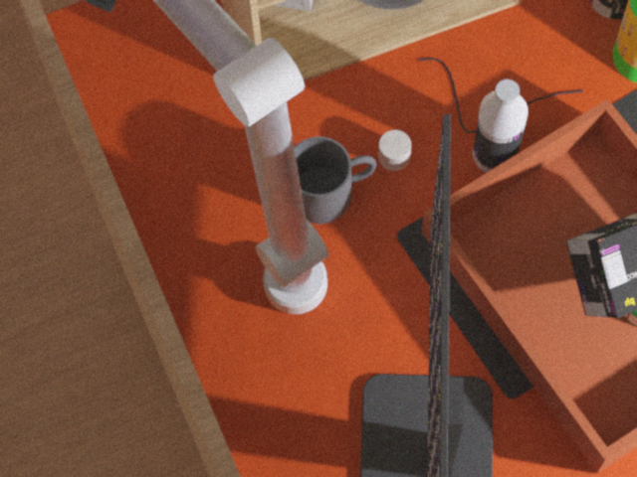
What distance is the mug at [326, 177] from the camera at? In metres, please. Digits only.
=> 2.24
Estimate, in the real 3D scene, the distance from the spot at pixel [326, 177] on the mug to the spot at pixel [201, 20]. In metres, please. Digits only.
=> 0.57
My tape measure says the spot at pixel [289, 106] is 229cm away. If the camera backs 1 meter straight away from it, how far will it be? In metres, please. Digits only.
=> 3.29
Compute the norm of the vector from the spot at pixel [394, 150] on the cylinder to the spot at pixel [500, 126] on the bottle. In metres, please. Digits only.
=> 0.17
